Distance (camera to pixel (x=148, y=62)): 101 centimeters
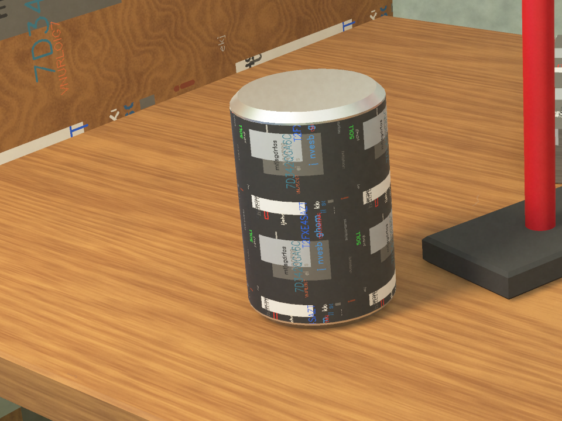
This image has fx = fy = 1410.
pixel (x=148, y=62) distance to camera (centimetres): 101
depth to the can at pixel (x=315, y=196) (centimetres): 64.4
